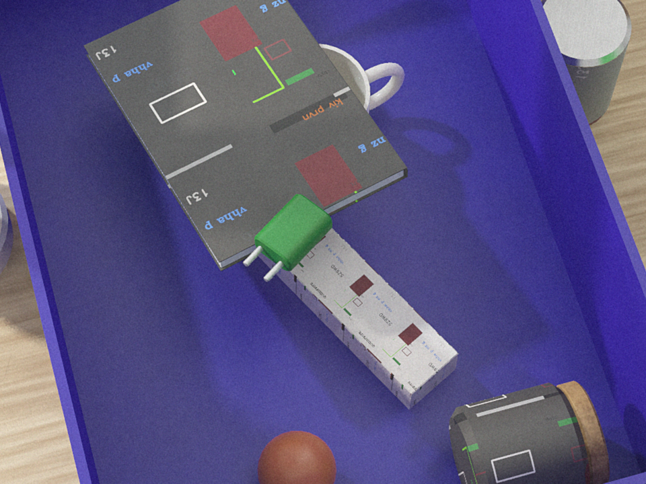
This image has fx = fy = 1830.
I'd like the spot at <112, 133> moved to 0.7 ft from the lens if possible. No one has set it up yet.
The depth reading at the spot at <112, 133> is 4.8 ft.
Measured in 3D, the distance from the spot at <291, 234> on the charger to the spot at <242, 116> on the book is 0.4 ft.
